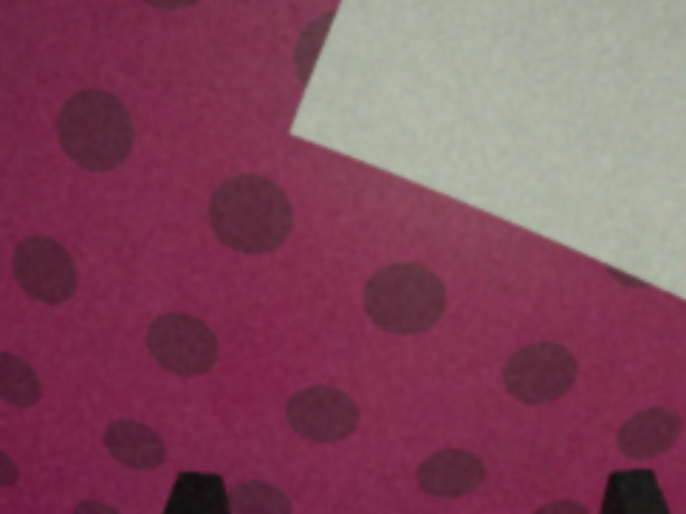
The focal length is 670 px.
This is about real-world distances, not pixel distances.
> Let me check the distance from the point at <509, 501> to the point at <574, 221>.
approx. 70mm
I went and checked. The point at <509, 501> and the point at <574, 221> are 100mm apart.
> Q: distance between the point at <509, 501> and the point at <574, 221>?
100mm
